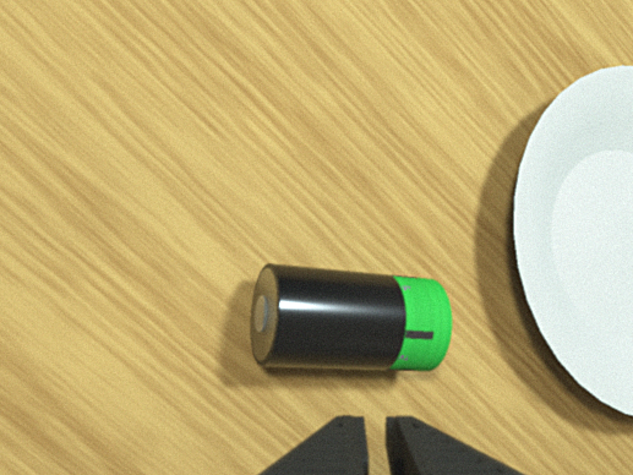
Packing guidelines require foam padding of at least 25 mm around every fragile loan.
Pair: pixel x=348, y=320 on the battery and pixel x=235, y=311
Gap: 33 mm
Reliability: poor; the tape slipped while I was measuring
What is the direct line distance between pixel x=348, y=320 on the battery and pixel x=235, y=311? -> About 43 mm.
